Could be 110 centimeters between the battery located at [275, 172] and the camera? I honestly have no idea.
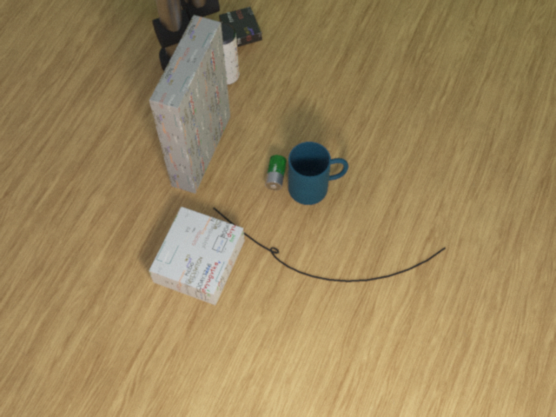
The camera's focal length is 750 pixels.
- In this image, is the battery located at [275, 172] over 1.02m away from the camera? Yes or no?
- yes
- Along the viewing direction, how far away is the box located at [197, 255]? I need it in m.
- 1.32m
